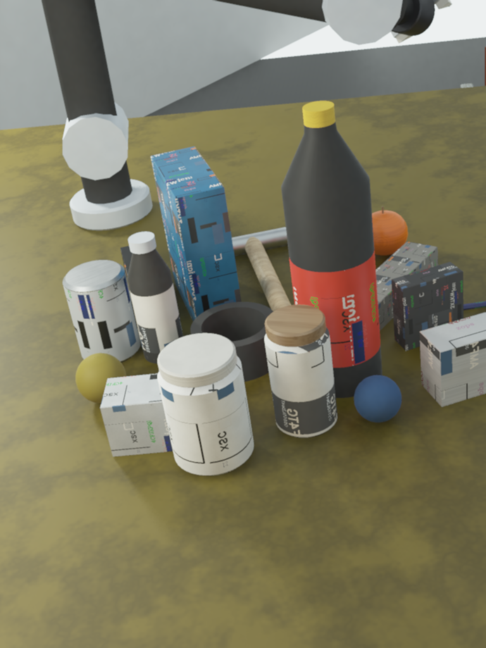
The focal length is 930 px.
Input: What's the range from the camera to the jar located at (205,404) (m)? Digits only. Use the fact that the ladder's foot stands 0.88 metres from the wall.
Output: 0.871
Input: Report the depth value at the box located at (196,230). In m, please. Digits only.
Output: 1.084
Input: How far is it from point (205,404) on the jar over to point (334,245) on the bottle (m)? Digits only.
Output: 0.2
